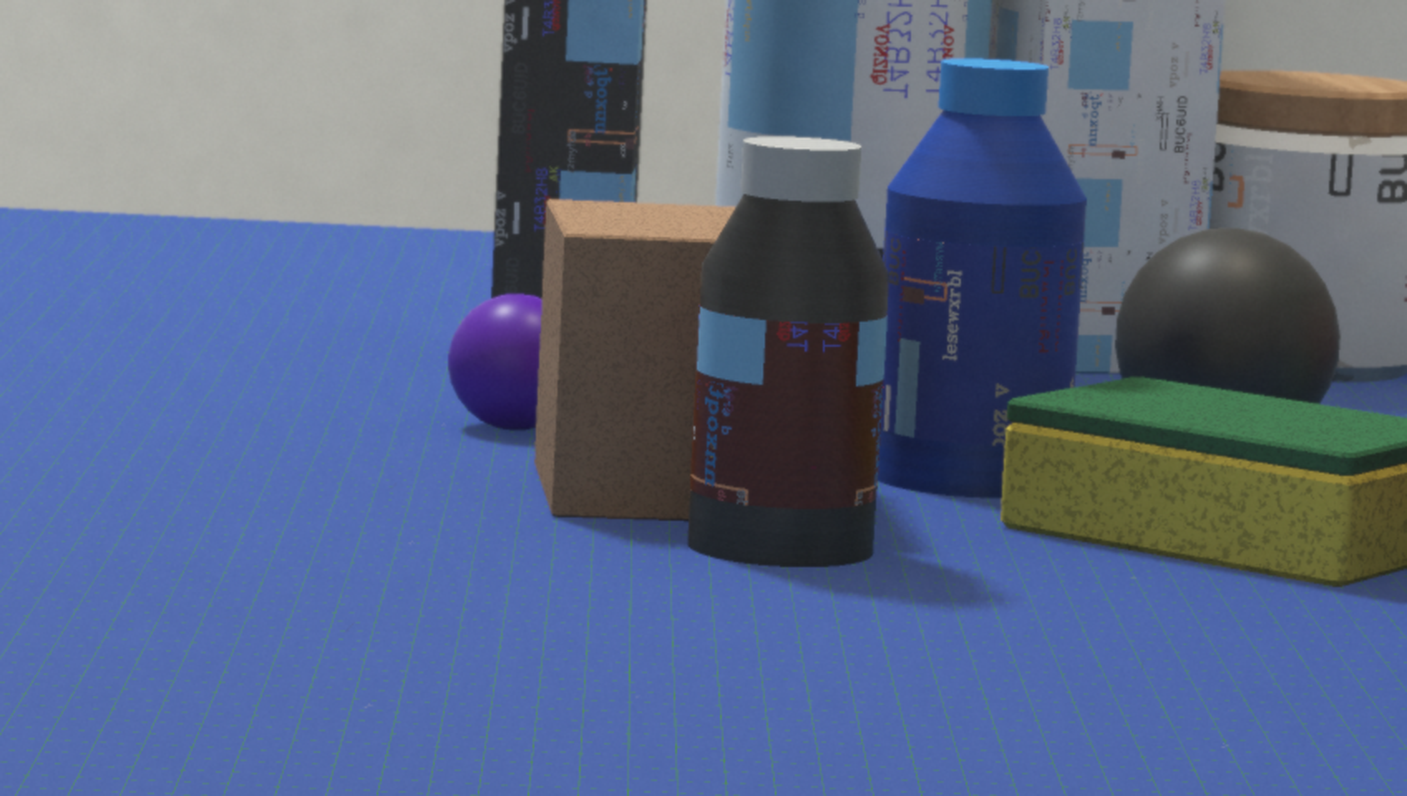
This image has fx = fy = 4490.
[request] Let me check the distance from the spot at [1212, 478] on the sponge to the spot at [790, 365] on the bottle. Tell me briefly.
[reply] Somewhere around 11.8 cm.
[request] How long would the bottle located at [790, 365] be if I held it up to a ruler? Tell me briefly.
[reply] Around 10.8 cm long.
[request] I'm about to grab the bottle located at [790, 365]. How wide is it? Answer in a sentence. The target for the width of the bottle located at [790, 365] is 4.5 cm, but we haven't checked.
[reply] I'd estimate 4.7 cm.
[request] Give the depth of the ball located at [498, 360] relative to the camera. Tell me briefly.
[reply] 129.3 cm from the camera.
